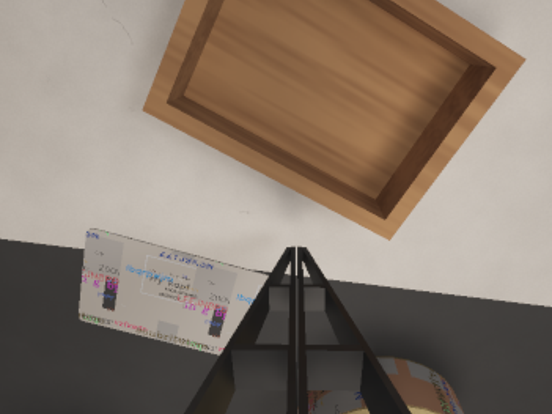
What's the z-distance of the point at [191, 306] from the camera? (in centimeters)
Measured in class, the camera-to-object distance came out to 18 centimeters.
18 cm
